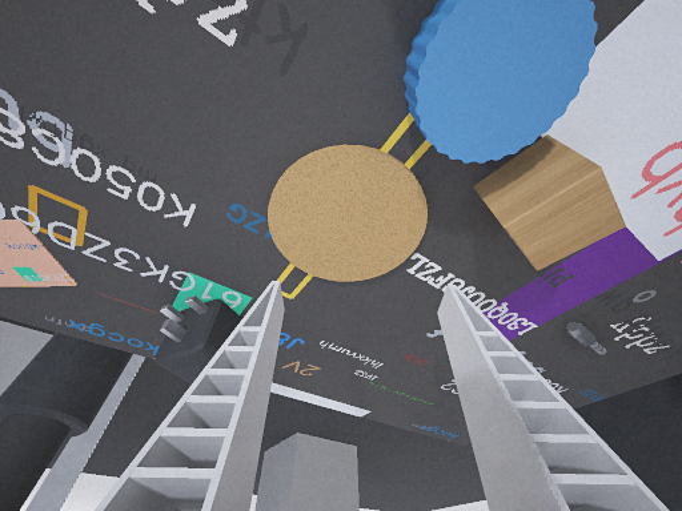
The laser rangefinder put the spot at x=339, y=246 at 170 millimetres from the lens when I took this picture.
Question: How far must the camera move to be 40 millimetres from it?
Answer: 130 millimetres

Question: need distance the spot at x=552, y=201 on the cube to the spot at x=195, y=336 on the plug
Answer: 202 millimetres

